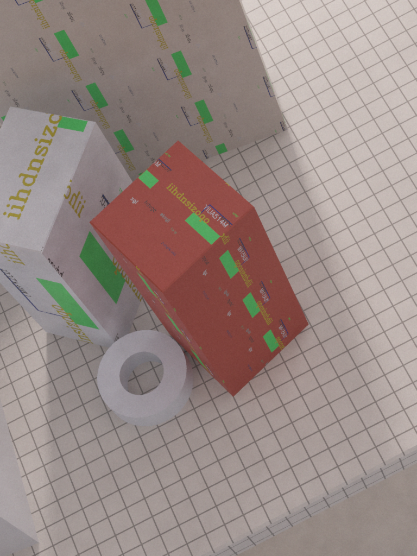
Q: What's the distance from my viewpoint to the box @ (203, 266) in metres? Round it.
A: 0.77 m
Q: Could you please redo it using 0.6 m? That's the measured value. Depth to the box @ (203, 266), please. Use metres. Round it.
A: 0.6 m
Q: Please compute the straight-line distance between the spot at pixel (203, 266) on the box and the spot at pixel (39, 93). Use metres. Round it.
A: 0.15 m
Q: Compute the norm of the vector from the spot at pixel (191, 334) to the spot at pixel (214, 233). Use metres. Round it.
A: 0.06 m
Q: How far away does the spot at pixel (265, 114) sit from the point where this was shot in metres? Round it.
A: 0.75 m
